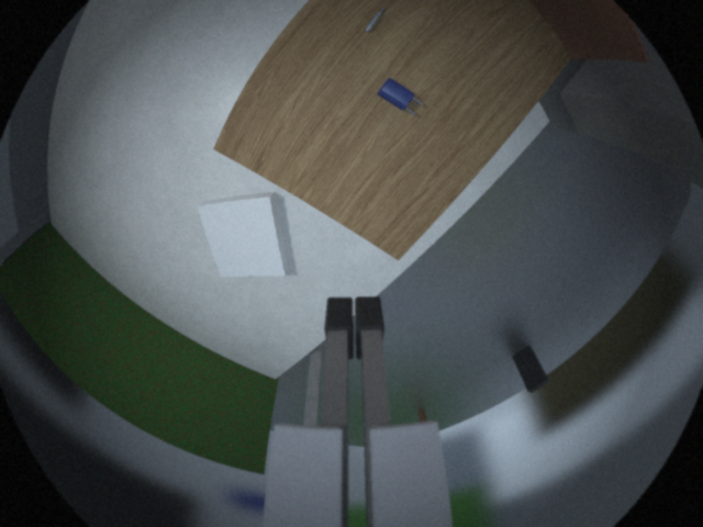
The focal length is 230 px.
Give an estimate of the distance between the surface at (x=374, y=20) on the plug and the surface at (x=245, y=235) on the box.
~38.6 cm
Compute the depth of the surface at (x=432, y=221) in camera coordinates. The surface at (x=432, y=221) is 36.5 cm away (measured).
36.5 cm.
